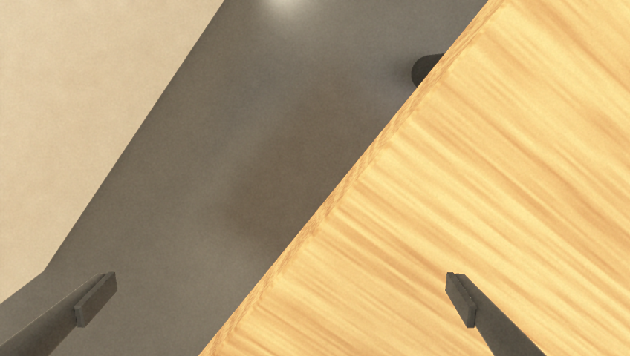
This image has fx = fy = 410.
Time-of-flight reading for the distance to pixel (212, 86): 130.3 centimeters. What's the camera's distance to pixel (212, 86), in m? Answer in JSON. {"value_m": 1.303}
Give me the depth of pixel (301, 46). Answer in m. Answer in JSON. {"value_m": 1.276}
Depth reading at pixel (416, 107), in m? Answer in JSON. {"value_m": 0.249}
